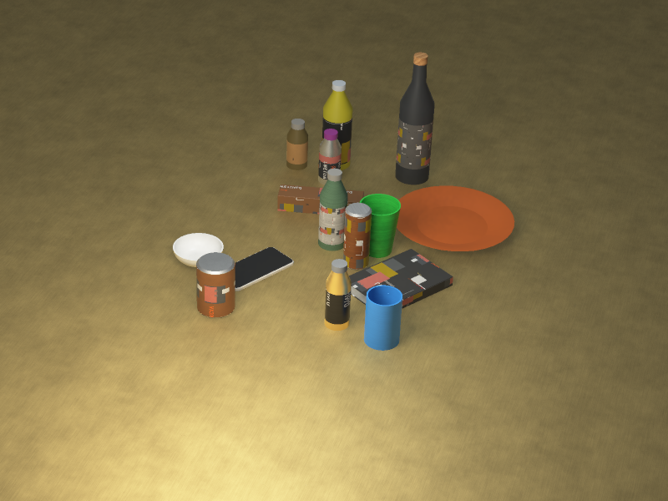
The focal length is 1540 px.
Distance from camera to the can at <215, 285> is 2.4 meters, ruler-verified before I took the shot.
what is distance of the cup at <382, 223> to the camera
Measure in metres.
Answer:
2.55
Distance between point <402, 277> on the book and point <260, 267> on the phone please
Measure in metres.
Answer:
0.24
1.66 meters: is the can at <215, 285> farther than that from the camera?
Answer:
yes
